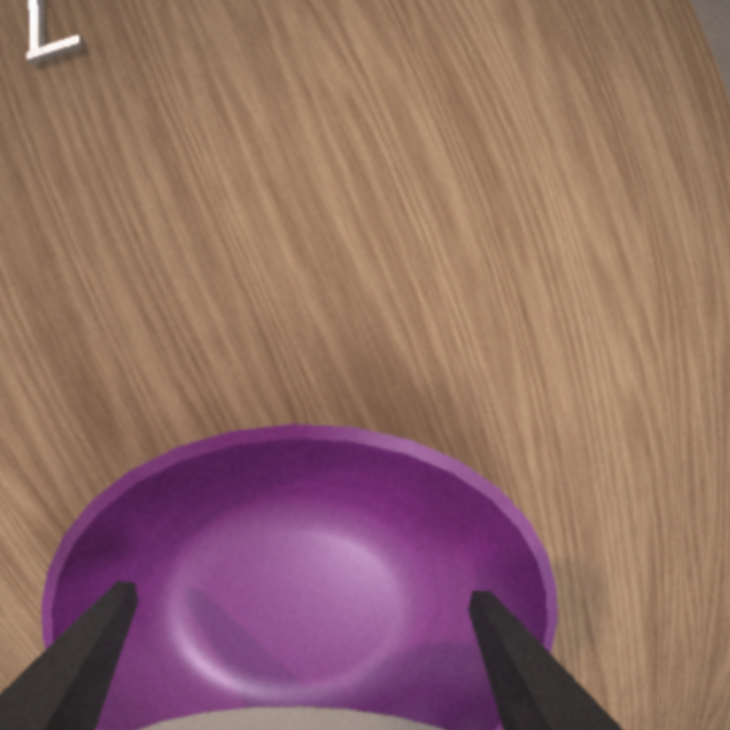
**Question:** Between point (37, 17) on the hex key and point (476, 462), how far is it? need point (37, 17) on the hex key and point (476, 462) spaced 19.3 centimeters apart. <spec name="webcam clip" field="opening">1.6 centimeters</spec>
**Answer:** Close to 17.2 centimeters.

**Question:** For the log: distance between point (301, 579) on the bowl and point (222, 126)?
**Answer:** Just about 12.4 centimeters.

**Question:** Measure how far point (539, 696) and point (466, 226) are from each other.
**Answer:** Just about 10.8 centimeters.

